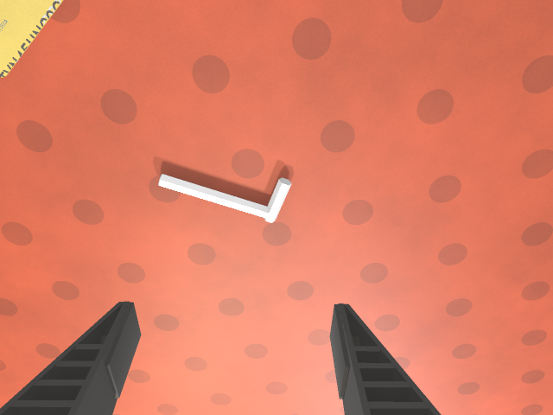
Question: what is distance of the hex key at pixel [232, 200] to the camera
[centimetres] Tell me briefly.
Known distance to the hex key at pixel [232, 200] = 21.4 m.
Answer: That 21.4 m doesn't fit this picture. I'd estimate 21.4 cm.

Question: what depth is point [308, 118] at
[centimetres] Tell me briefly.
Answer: Close to 19.5 cm.

